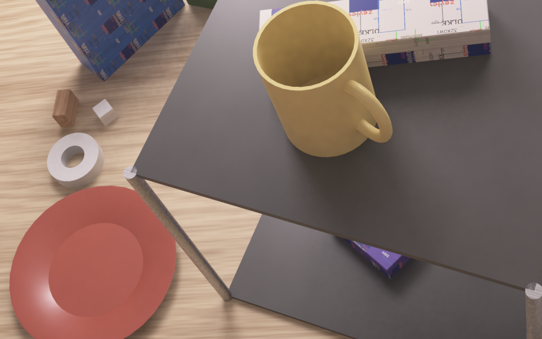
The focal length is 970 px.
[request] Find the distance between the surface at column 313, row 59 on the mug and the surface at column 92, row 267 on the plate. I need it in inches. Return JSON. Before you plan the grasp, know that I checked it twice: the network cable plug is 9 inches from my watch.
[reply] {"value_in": 19}
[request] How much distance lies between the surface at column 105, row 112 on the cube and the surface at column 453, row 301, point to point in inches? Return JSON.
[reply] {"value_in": 20}
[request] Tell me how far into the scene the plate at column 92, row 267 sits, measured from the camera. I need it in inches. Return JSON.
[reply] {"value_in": 46}
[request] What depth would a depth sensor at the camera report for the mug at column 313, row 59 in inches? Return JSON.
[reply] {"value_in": 32}
